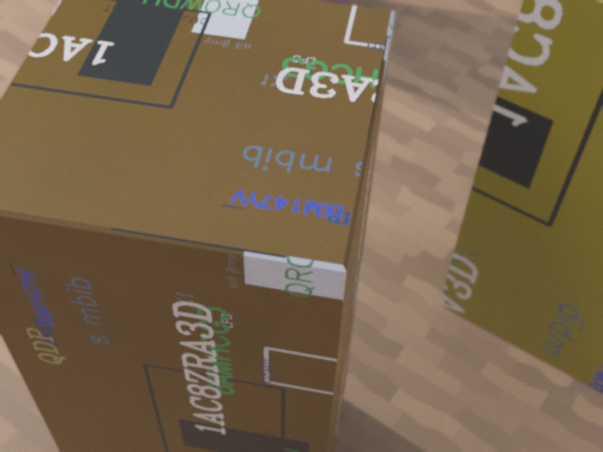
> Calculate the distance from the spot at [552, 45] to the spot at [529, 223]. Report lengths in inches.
3
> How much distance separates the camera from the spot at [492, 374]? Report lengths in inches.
13.4
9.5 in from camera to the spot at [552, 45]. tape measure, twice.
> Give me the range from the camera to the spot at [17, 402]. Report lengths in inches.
12.9
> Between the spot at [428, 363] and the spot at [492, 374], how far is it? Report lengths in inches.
1
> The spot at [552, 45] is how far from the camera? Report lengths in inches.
9.5
